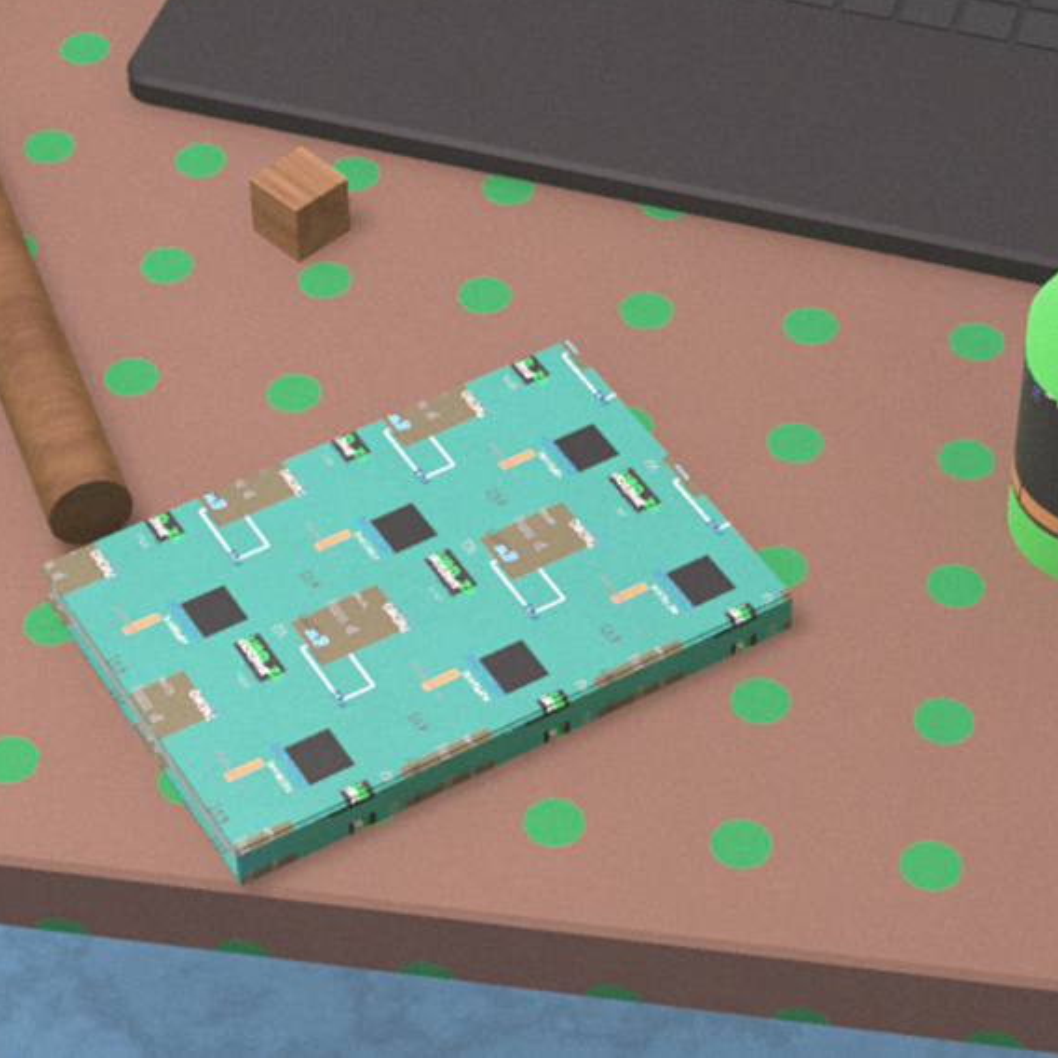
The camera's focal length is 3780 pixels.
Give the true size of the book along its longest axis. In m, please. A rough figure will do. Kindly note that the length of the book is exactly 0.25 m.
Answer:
0.25 m
